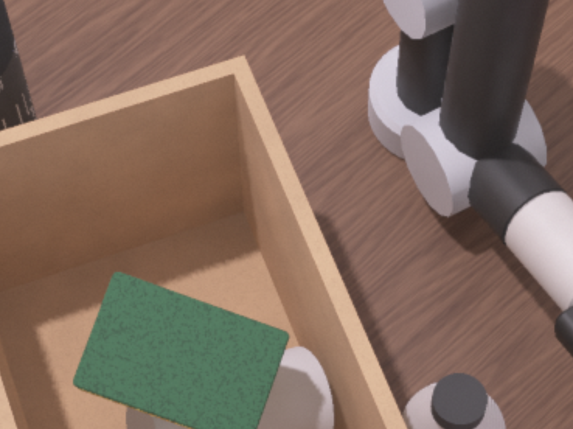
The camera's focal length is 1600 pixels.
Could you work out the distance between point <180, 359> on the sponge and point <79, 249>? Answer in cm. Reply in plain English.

The distance is about 19.7 centimeters.

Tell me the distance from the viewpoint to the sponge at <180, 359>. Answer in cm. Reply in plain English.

About 87.9 centimeters from the camera.

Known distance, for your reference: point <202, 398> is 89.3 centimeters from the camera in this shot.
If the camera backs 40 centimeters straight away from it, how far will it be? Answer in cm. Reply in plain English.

That would be 129.3 centimeters.

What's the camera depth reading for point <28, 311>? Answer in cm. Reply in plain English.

The depth is 107.5 centimeters.

